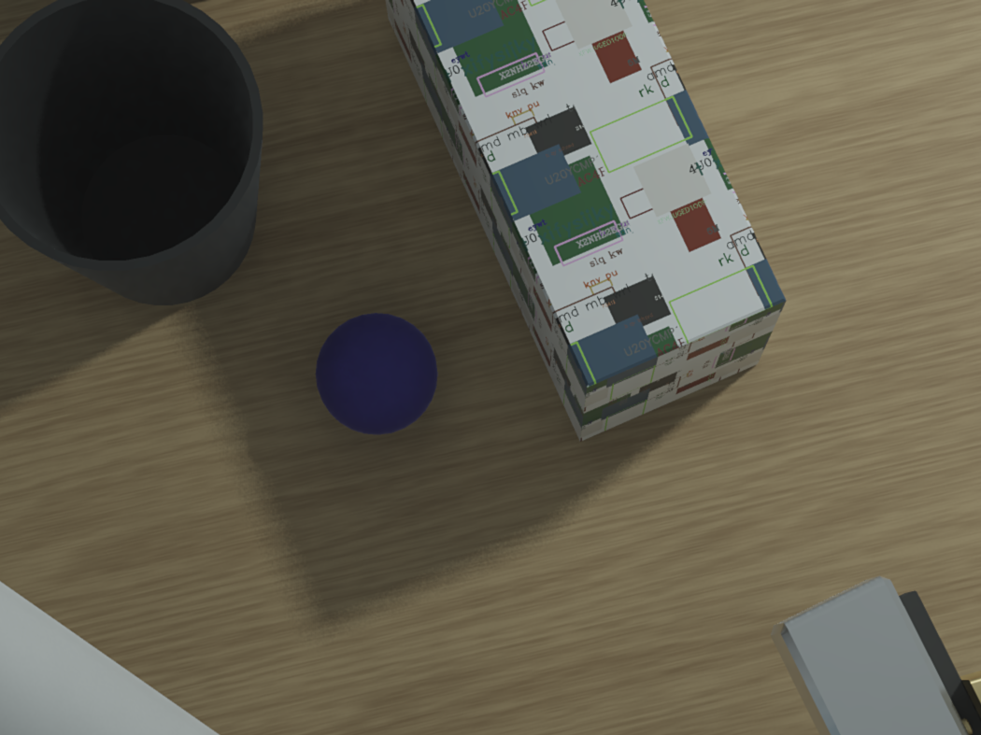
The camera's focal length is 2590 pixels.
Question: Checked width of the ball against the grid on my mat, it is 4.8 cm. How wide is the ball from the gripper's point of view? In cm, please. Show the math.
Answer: True size: about 4.8 cm (as stated)
So the width is 4.8 cm.
